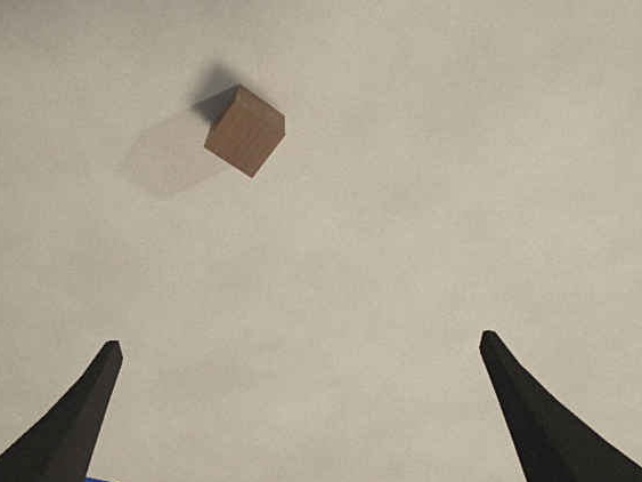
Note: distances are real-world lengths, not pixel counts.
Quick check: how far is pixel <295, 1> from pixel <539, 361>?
23.4 centimetres

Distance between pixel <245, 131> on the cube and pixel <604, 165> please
16 centimetres

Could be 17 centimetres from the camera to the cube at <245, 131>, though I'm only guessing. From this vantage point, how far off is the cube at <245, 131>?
18.4 centimetres

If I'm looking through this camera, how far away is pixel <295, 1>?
18.2 centimetres

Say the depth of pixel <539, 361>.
29.2 centimetres

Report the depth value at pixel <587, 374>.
30.1 centimetres

